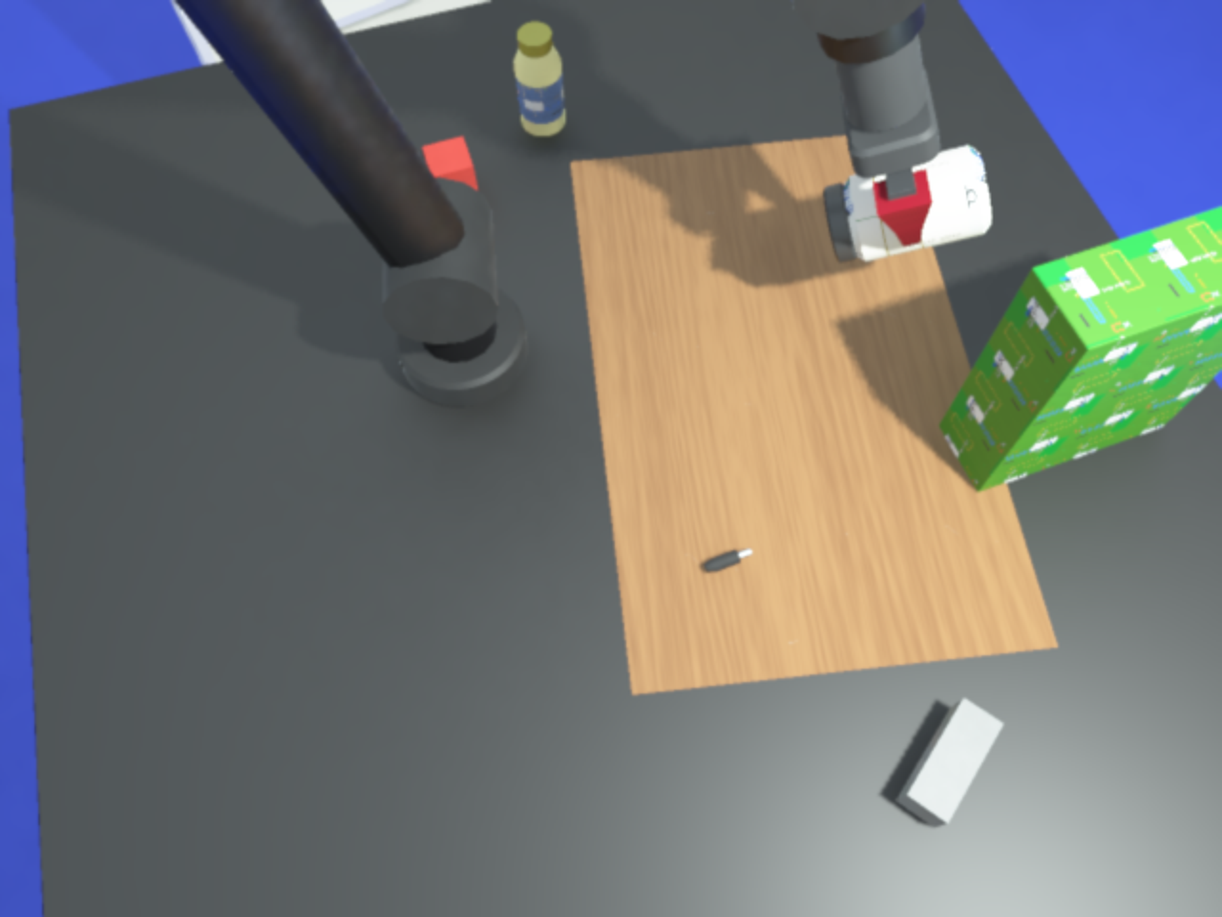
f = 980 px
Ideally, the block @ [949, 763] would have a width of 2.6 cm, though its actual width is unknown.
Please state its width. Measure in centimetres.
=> 3.3 centimetres wide.
